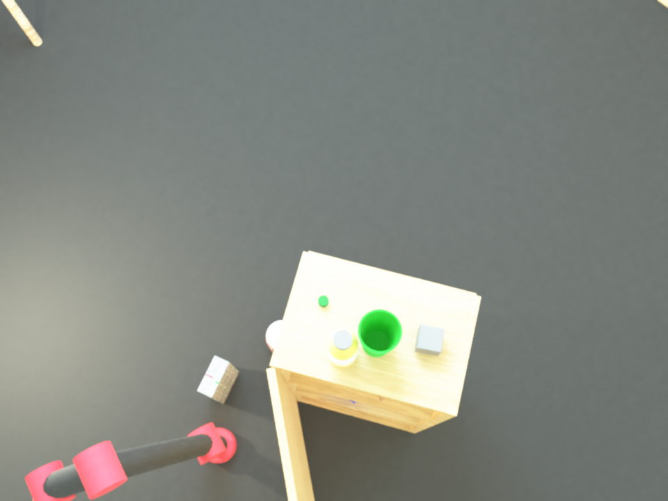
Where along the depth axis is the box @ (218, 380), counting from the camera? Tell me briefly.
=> Maybe 155.7 cm.
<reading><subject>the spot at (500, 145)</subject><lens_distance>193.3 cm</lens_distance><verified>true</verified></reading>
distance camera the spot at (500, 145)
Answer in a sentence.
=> The answer is 193.3 cm.
